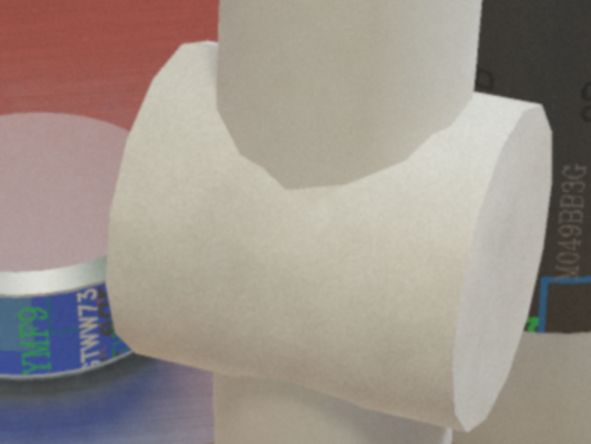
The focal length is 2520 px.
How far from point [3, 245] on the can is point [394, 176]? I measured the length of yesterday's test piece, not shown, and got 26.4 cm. 22.9 cm
